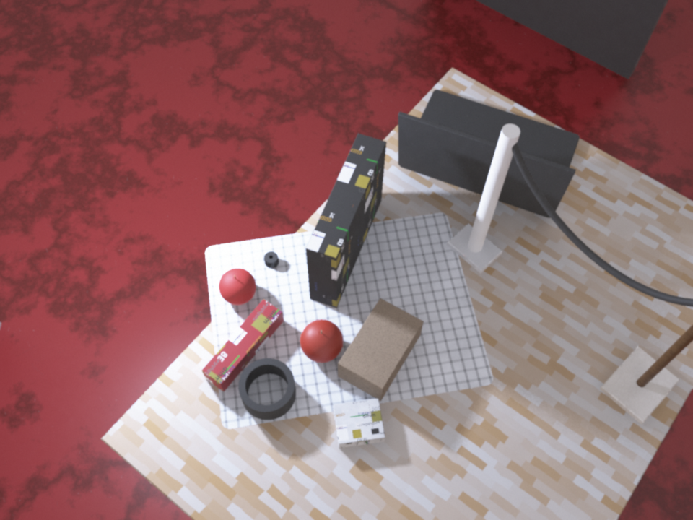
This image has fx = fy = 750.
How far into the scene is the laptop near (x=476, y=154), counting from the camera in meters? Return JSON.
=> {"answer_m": 1.44}
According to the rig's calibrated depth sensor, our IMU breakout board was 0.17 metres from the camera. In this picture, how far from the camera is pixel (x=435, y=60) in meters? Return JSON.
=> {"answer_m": 2.61}
